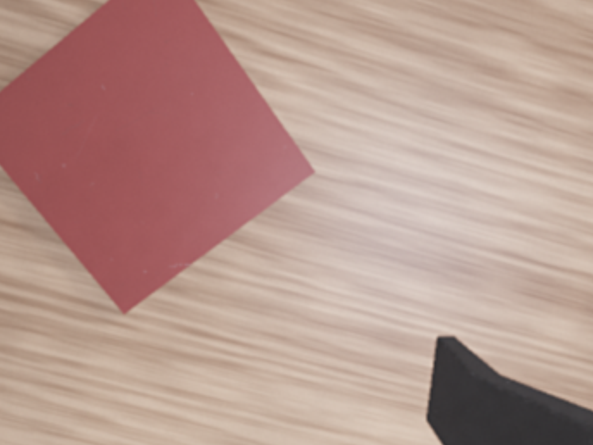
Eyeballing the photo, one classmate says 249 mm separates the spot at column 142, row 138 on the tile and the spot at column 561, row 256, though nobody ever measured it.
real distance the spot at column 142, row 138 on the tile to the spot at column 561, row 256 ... 188 mm
